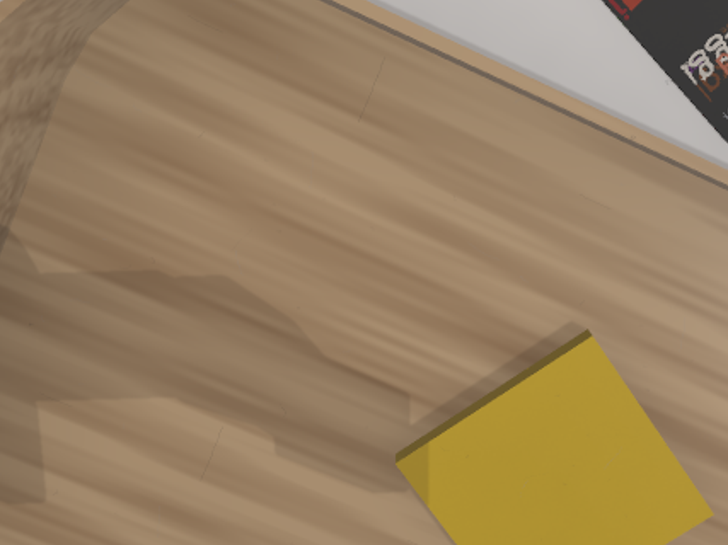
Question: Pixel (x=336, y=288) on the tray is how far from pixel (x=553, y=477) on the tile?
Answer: 6.2 cm

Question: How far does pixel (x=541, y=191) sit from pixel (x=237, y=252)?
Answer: 6.4 cm

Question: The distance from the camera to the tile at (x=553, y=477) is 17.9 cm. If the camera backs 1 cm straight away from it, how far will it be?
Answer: 18.9 cm

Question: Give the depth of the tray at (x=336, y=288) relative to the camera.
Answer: 17.5 cm

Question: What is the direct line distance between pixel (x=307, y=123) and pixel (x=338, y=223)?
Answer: 2.1 cm

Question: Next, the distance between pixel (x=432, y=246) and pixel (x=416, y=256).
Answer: 0.4 cm

